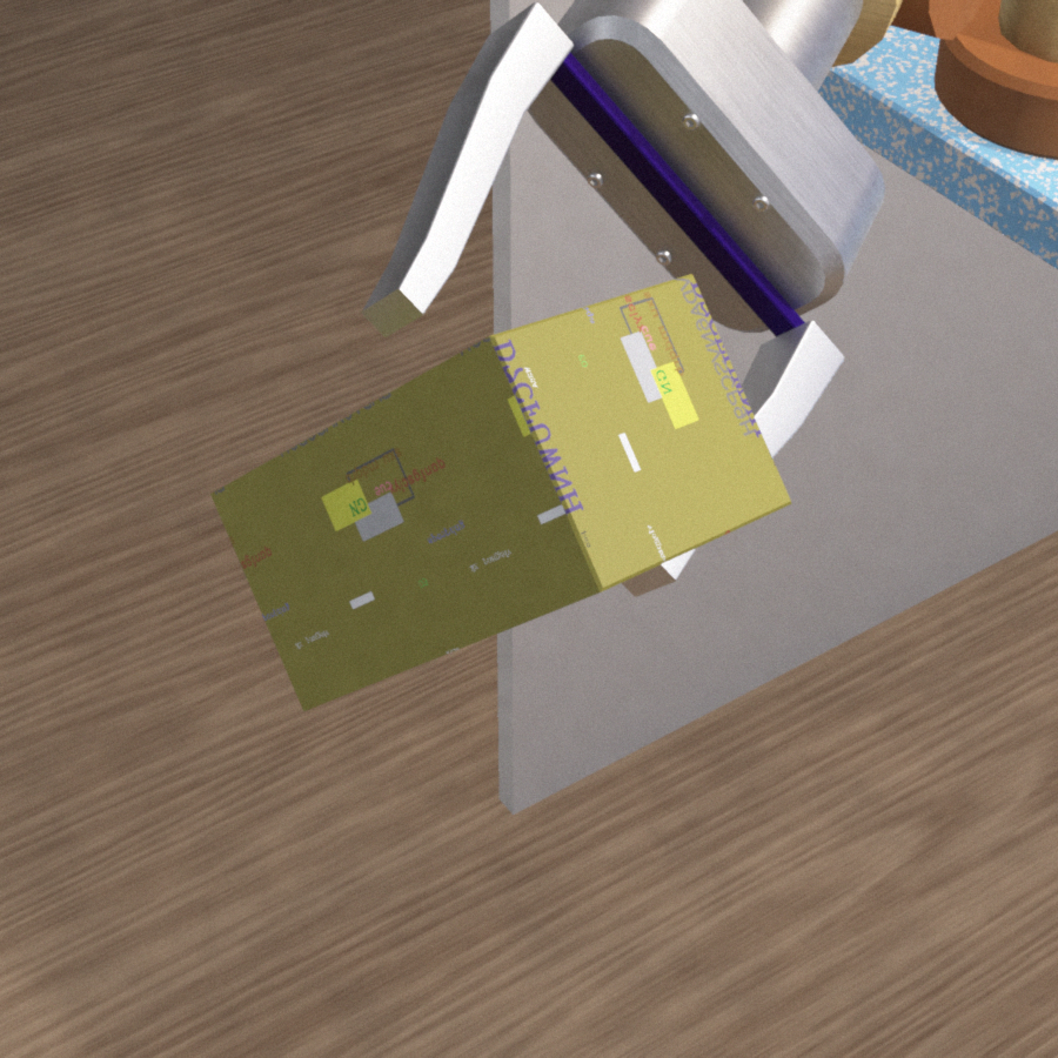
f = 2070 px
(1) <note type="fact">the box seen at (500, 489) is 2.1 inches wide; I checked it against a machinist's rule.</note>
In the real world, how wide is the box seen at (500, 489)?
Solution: 2.1 inches
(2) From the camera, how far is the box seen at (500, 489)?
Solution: About 15.9 inches
